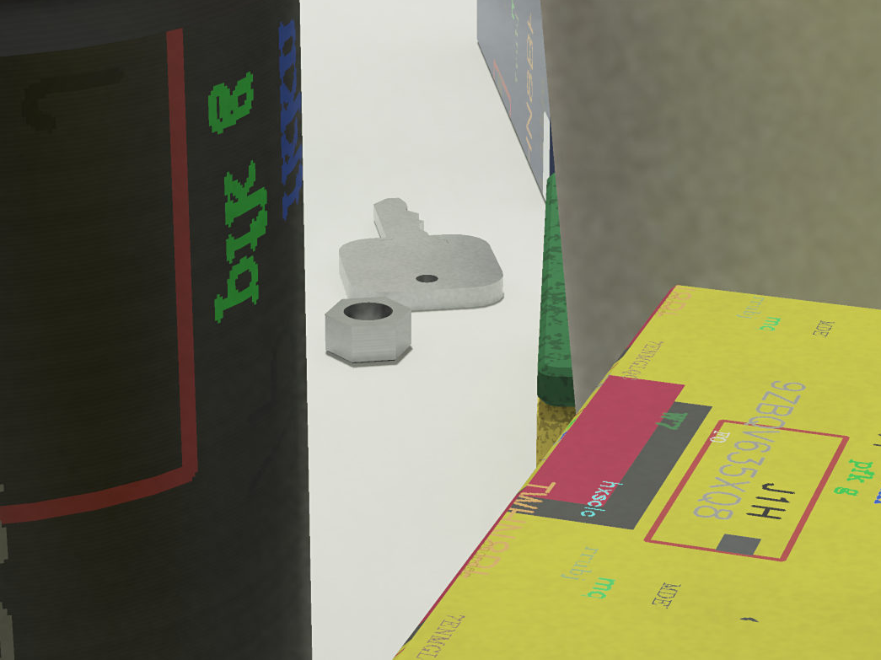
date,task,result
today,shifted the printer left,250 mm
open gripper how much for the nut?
14 mm
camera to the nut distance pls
484 mm
